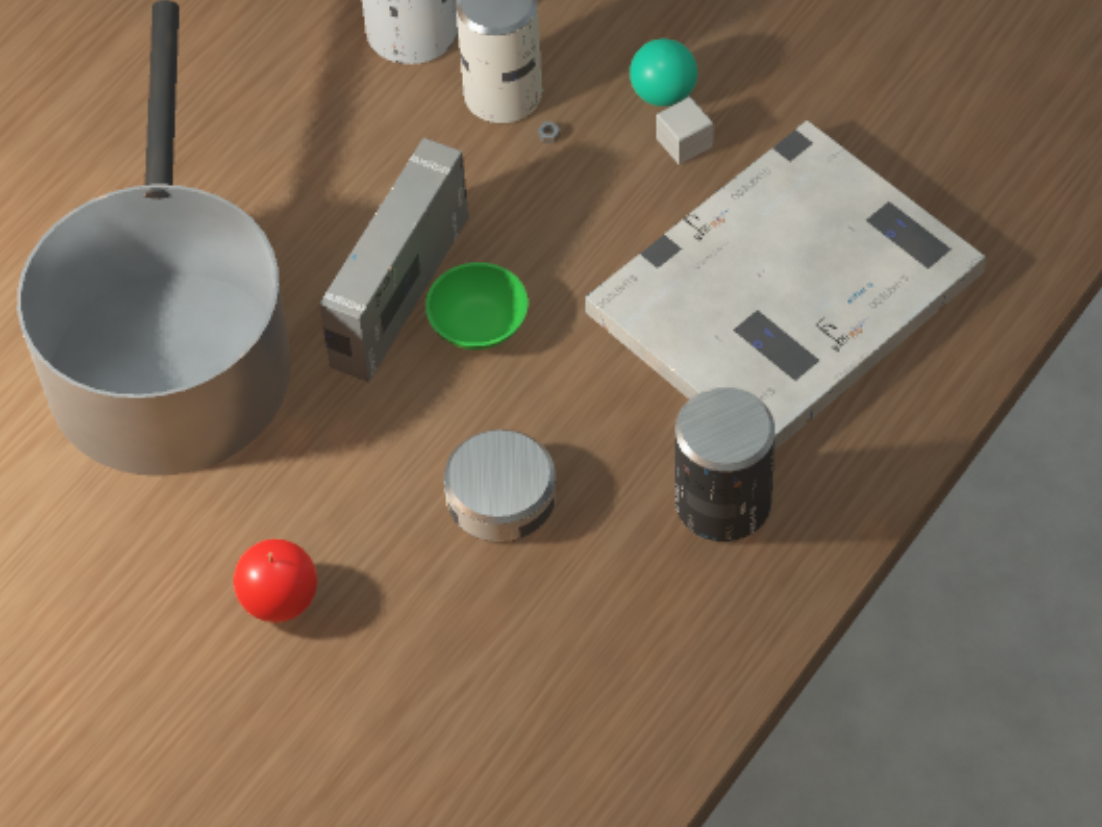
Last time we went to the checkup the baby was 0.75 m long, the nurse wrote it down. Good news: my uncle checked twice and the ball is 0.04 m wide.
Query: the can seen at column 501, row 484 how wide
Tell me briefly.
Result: 0.06 m
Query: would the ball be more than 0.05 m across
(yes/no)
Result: No.
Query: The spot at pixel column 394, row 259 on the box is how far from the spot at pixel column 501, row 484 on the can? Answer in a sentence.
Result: I get 0.14 m.
